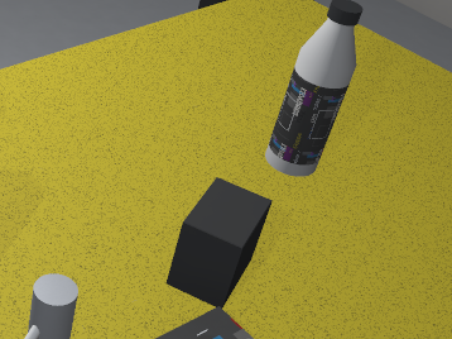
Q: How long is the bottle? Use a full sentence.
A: The overall length of the bottle works out to 181 millimetres.
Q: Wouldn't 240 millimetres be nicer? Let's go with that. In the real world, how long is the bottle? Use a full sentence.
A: The true length of the bottle, not its pixel size, is 181 millimetres.
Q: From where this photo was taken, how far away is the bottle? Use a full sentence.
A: The bottle sits 779 millimetres from the camera.
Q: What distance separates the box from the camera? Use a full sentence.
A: The depth of the box is 635 millimetres.
